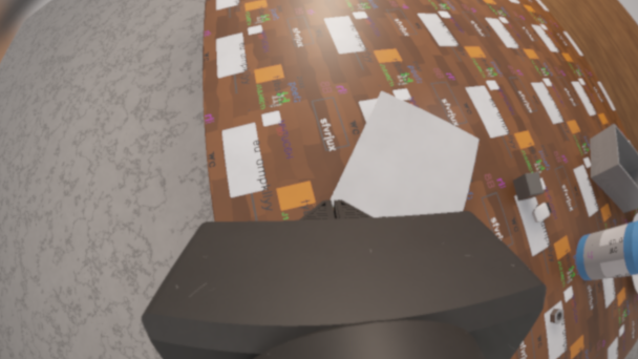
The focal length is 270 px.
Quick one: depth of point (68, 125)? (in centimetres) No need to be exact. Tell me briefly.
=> Around 134 cm.
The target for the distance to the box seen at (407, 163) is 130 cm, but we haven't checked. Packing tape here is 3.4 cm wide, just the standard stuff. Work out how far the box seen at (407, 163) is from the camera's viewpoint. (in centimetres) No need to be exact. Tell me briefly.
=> About 24 cm from the camera.
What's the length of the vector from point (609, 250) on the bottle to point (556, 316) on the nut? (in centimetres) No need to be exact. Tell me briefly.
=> 11 cm
